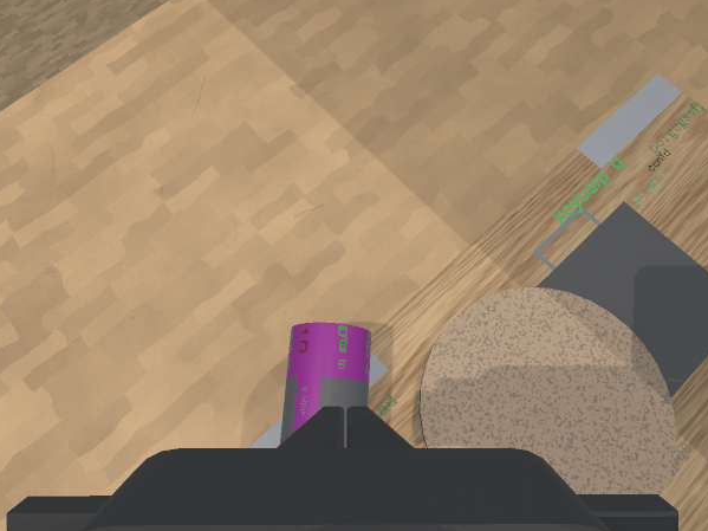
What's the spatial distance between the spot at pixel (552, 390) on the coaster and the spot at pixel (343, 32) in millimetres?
212
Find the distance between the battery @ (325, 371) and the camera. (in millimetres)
194
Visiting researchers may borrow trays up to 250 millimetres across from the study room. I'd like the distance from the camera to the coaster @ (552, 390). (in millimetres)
220
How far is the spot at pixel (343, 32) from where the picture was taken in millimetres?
286
